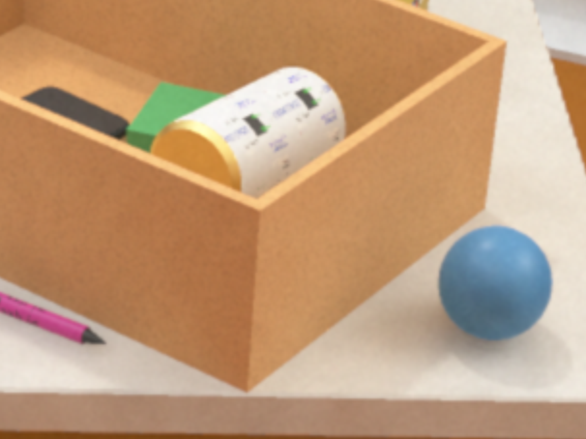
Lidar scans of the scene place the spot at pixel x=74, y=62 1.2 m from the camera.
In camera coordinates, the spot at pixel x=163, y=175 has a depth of 0.96 m.
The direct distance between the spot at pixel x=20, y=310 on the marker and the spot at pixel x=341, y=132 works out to 0.17 m.
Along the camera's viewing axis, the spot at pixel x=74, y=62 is 1.2 m out.
